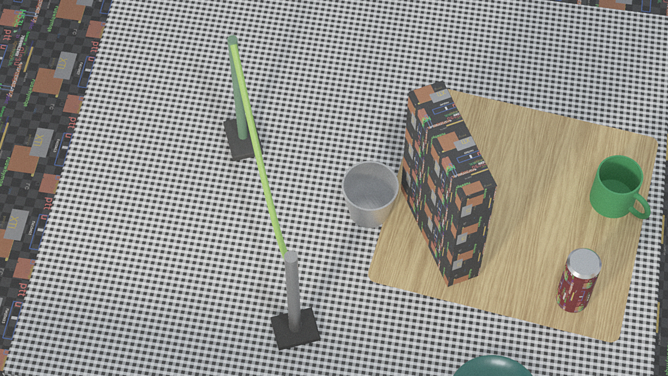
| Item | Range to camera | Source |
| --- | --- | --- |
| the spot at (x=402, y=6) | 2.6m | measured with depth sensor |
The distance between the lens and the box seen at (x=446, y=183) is 2.11m.
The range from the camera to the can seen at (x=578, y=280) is 2.19m.
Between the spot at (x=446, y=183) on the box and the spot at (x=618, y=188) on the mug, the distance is 0.43m.
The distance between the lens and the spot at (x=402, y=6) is 2.6m.
